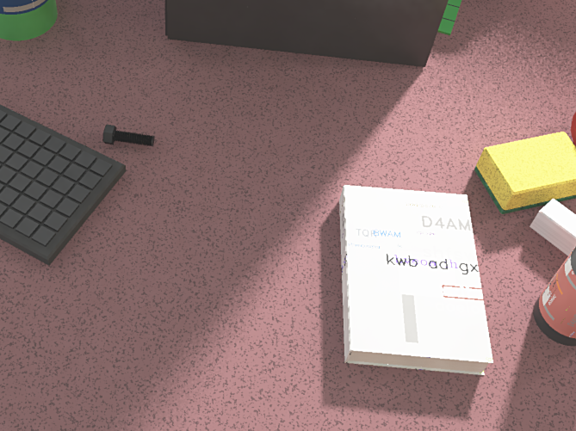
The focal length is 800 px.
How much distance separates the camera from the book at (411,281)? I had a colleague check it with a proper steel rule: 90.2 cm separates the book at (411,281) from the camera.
It's 90.2 cm, as stated.
